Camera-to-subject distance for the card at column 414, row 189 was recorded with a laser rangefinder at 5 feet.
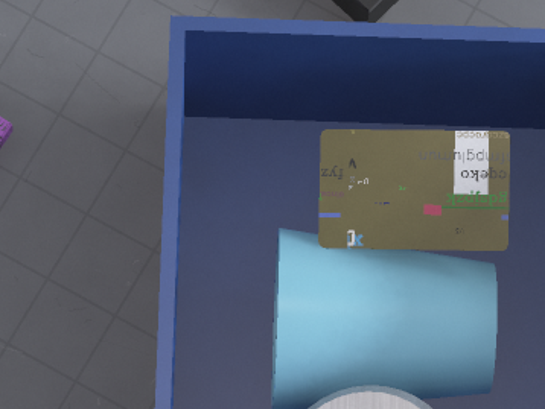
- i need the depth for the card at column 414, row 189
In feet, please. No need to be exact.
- From what you told me, 5 feet.
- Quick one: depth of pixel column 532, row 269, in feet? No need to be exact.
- Depth: 5 feet.
